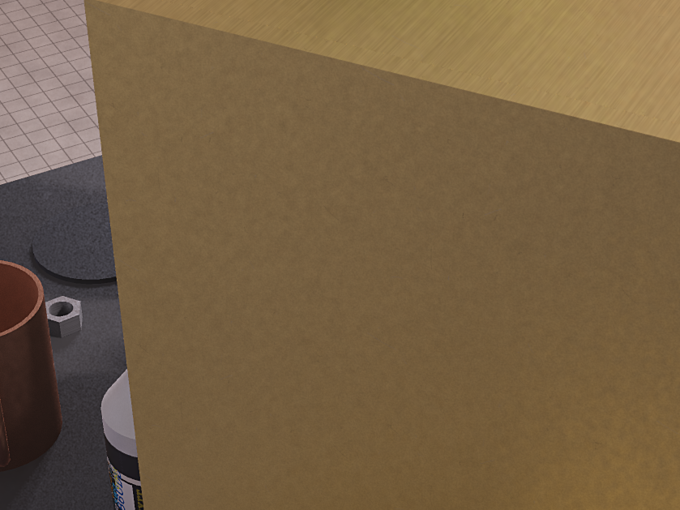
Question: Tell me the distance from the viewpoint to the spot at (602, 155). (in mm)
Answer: Approx. 536 mm

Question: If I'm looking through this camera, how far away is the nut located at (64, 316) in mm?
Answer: Approx. 1285 mm

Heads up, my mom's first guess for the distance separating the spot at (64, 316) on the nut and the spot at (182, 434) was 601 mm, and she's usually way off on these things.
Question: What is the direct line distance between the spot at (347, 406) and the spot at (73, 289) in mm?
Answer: Approx. 716 mm

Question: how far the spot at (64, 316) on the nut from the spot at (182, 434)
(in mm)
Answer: Approx. 607 mm

